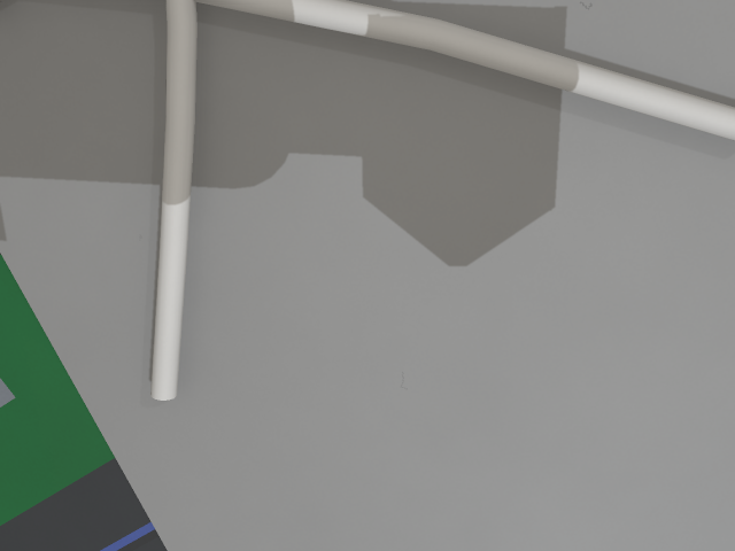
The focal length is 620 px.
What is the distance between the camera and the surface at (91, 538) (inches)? 7.1 in
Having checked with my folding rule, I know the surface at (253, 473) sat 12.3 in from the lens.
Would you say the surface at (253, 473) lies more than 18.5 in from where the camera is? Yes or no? no
